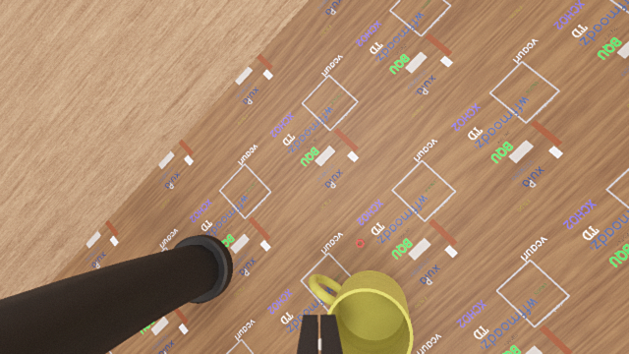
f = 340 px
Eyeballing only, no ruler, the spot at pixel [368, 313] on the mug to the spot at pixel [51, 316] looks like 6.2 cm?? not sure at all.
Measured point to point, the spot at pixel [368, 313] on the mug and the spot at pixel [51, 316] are 32.5 cm apart.
